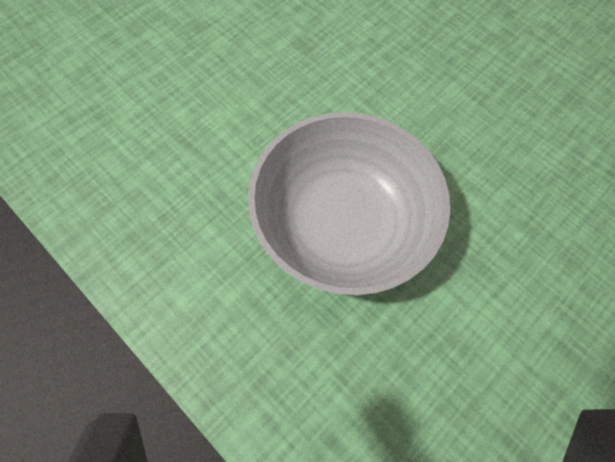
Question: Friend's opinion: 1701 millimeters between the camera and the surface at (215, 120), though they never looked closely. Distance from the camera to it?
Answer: Along the camera's viewing axis, the surface at (215, 120) is 262 millimeters out.

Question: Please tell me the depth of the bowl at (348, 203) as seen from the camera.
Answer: Relative to the camera, the bowl at (348, 203) sits at a depth of 240 millimeters.

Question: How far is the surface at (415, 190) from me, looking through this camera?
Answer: Relative to the camera, the surface at (415, 190) sits at a depth of 232 millimeters.

